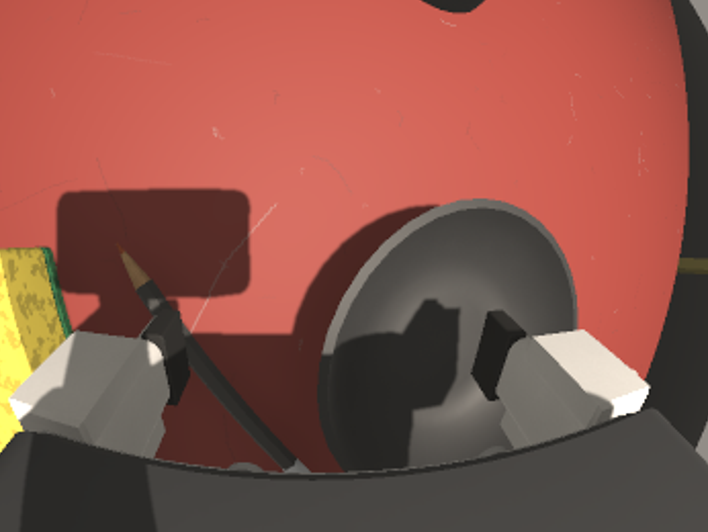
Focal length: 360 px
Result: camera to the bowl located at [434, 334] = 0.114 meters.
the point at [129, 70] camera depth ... 0.08 meters
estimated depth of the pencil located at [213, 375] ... 0.091 meters
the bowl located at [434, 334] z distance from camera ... 0.114 meters
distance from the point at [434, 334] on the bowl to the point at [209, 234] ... 0.077 meters
